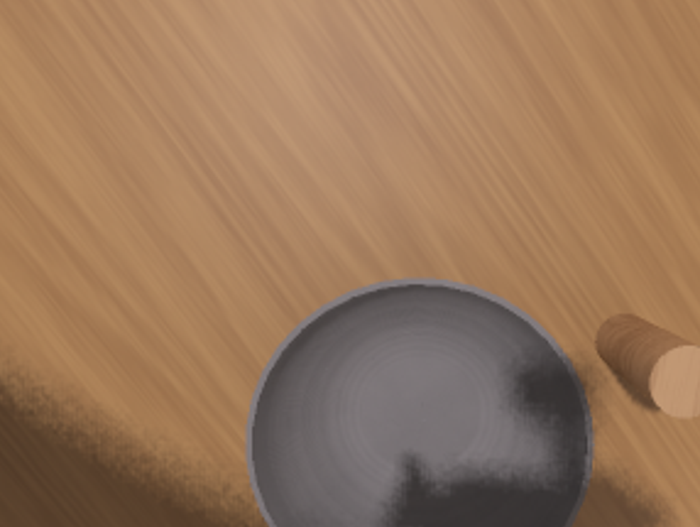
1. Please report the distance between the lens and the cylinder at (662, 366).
~20.9 centimetres
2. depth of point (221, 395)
~31.7 centimetres
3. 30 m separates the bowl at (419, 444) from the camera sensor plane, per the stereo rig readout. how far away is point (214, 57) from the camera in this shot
~30.1 centimetres
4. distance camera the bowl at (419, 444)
Roughly 29.9 centimetres. The 30 m figure must have the wrong number or unit.
